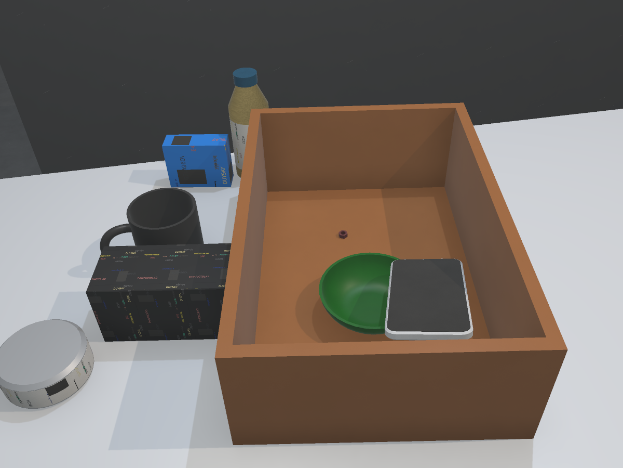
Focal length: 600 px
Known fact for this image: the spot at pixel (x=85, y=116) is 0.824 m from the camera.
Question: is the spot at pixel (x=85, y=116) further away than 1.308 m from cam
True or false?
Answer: false

